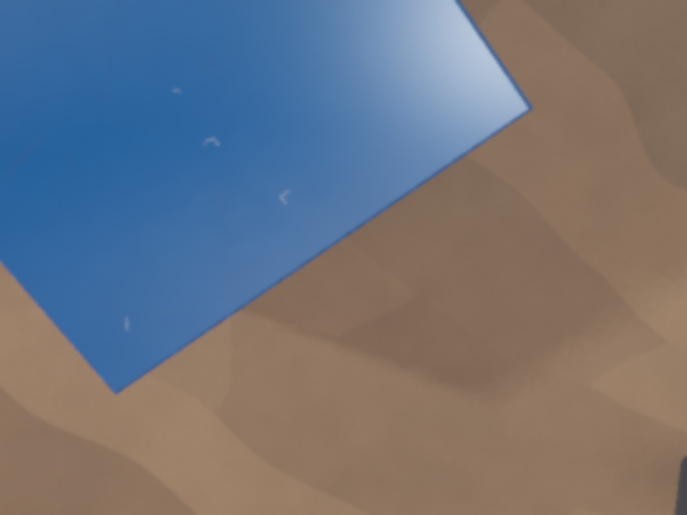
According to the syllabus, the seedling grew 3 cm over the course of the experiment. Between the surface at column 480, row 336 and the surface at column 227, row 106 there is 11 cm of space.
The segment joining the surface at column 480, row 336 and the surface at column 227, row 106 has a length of 11 cm.
